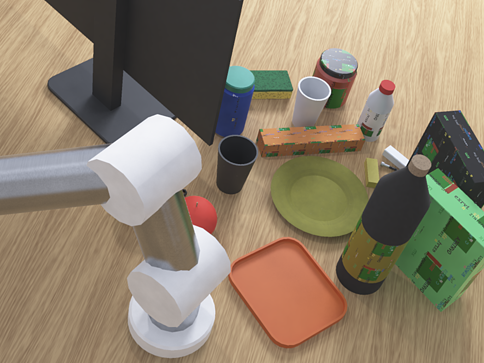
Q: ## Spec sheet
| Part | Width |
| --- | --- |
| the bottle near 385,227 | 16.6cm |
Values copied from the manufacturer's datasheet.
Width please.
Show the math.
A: Physical size ~ 16.6 cm (given)
No estimate is needed, so the answer is 16.6 cm.
